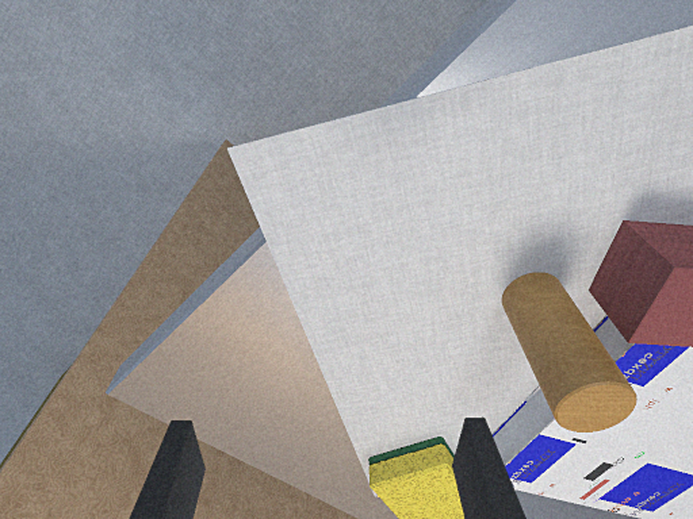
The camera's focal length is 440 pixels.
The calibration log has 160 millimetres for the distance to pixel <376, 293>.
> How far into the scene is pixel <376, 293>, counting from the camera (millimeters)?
160 millimetres
